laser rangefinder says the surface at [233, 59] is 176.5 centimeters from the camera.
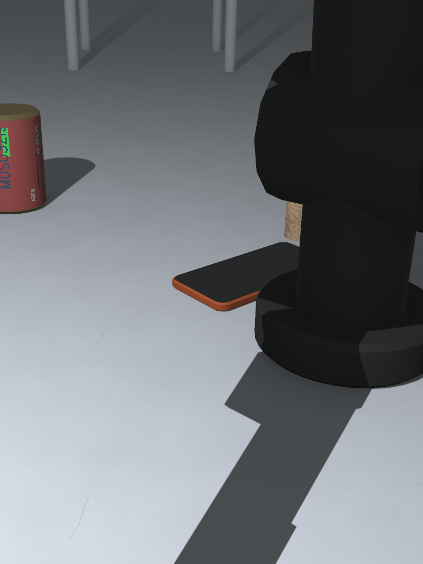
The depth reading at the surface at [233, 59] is 176.5 centimeters.
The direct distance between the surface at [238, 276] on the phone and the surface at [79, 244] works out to 18.2 centimeters.
